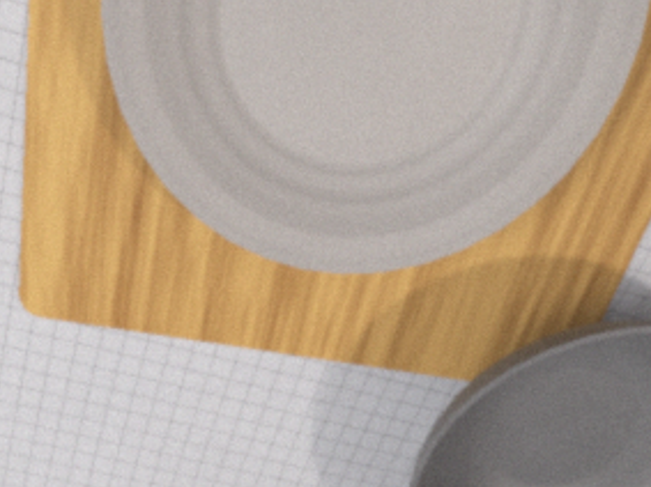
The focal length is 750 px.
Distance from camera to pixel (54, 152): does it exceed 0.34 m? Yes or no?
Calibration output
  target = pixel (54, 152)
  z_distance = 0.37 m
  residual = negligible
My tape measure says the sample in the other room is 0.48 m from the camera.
yes

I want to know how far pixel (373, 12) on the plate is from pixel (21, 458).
0.33 m

